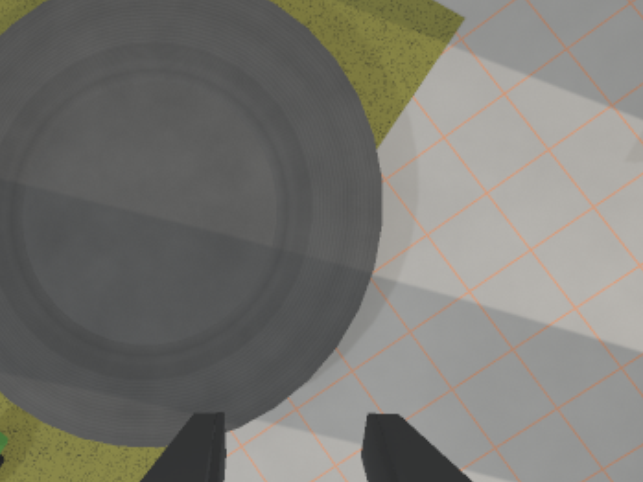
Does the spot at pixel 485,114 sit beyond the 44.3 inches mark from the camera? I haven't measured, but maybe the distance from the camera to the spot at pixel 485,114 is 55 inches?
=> no
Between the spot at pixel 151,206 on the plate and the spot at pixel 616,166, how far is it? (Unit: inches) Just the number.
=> 9.8
